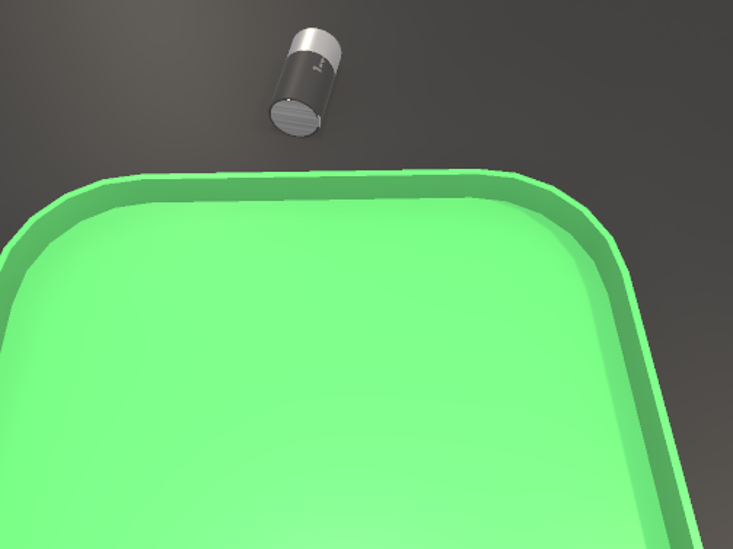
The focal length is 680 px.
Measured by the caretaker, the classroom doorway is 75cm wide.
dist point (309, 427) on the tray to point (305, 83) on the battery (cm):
16
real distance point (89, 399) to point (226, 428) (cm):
6
